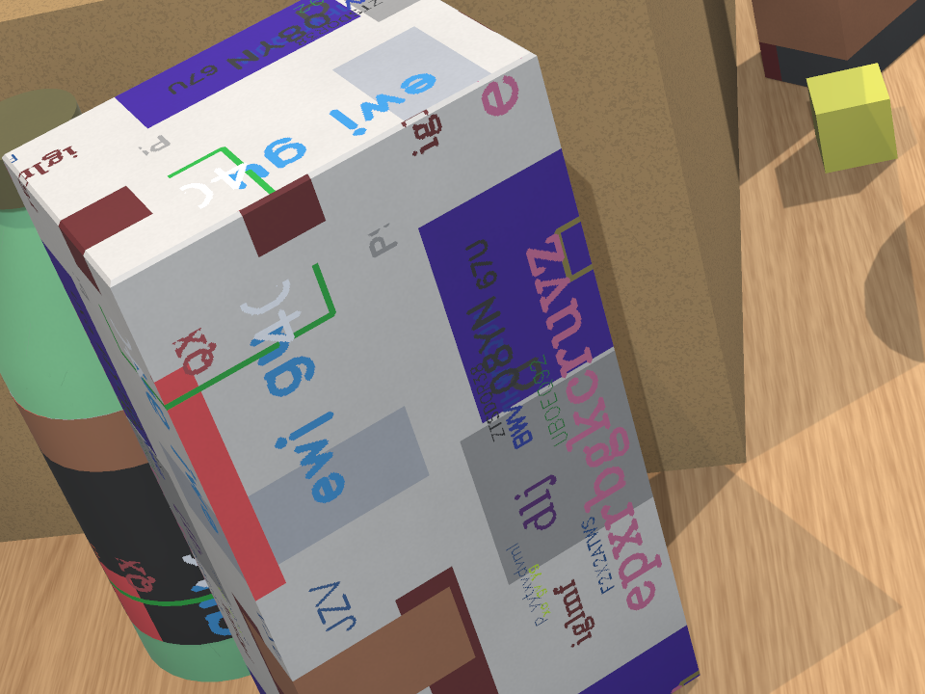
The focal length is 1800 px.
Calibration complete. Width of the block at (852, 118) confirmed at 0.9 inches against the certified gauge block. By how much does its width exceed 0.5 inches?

0.4 inches

